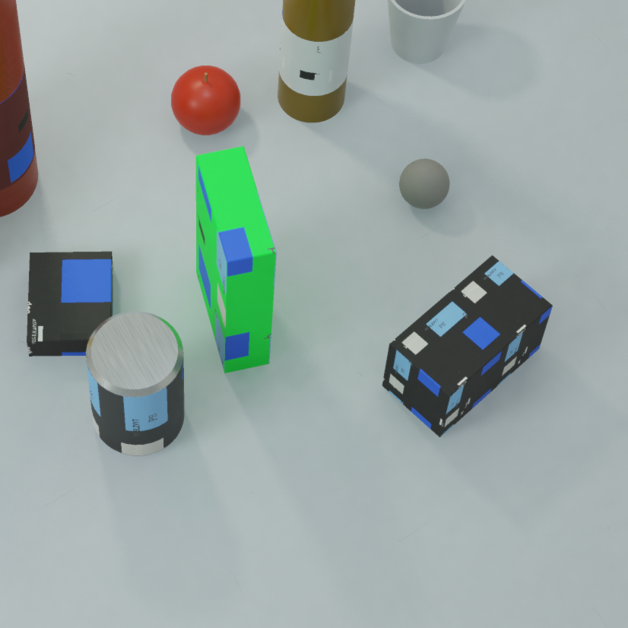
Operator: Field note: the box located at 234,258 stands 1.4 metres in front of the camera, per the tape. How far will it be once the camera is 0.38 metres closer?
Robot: 1.02 metres
